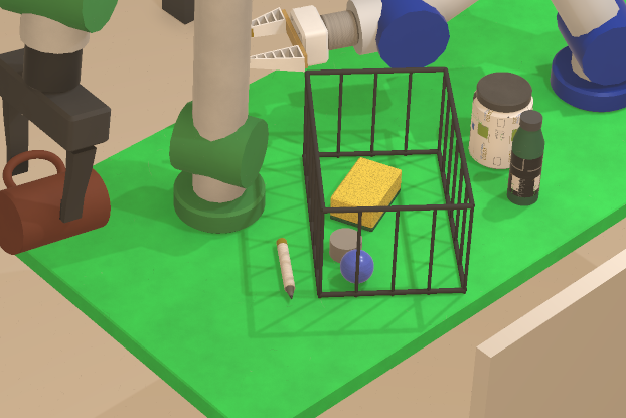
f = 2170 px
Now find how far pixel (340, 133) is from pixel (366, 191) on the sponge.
0.12 m
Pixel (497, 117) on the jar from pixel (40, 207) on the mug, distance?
0.83 m
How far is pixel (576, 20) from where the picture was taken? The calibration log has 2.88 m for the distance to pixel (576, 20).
2.88 m
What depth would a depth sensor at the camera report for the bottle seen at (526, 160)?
2.75 m
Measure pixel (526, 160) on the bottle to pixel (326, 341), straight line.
0.37 m
